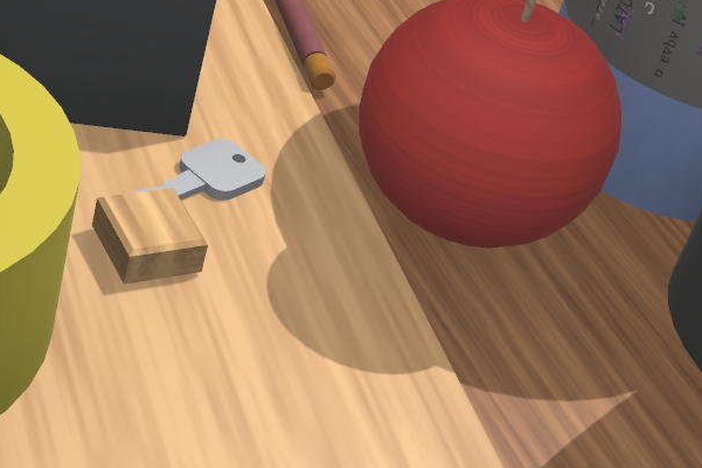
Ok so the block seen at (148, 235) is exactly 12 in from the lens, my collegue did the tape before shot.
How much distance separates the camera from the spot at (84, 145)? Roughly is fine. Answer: 13 in
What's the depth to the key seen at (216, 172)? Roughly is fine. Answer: 13 in
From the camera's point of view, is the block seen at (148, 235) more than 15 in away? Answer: No
